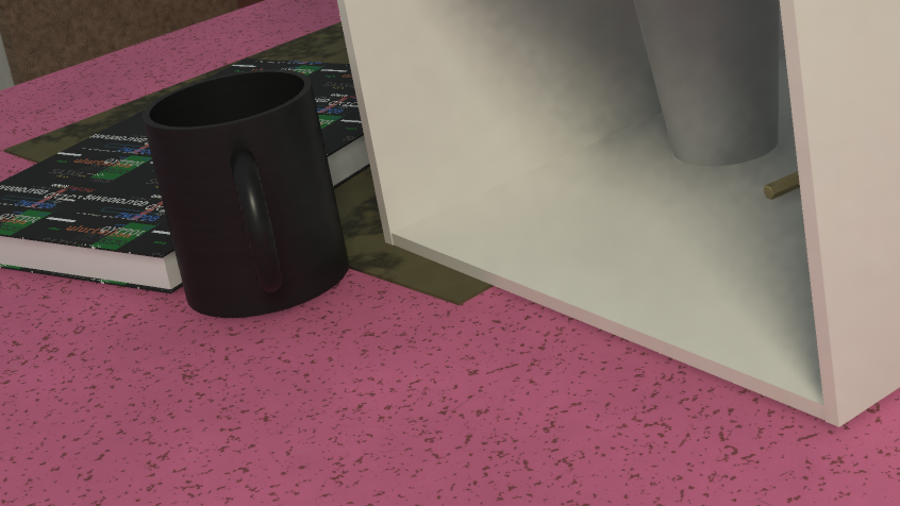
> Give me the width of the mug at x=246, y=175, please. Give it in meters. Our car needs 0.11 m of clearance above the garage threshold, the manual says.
Approximately 0.069 metres.
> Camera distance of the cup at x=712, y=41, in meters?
Approximately 0.726 metres.
